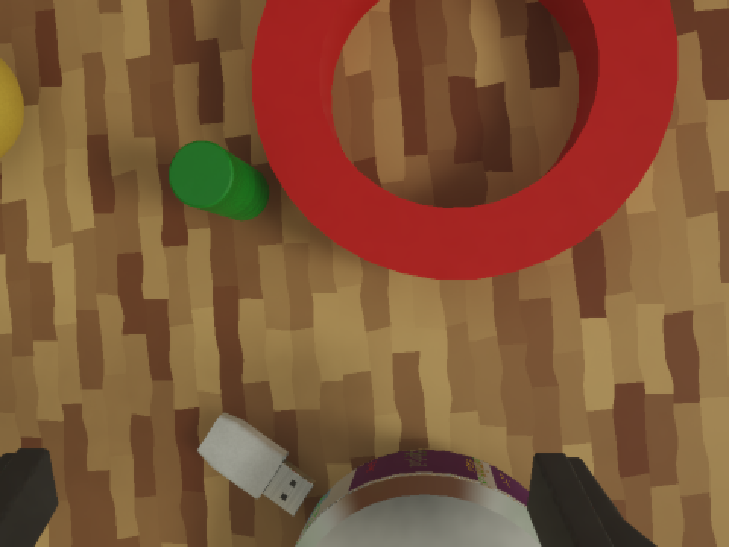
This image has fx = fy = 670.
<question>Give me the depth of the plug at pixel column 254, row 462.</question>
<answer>8.1 inches</answer>
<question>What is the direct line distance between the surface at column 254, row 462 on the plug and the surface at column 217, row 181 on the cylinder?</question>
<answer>3.5 inches</answer>
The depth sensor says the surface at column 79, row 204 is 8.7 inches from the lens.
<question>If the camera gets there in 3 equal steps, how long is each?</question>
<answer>2.9 inches</answer>
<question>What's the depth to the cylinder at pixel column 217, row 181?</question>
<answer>6.8 inches</answer>
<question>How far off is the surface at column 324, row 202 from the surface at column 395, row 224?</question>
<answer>0.8 inches</answer>
